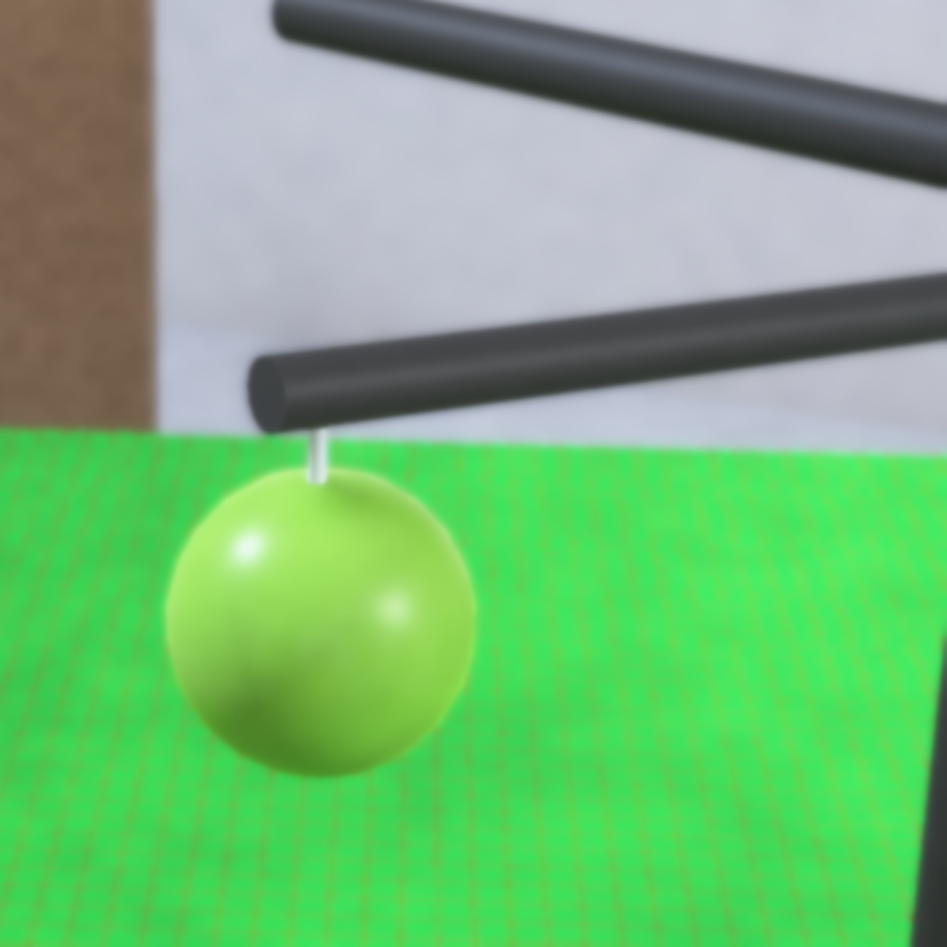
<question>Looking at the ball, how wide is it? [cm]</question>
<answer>Roughly 4.1 cm.</answer>
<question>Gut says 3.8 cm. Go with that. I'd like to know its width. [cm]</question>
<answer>Roughly 4.1 cm.</answer>
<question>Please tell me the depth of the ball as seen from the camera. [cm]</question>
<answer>Roughly 33.6 cm.</answer>
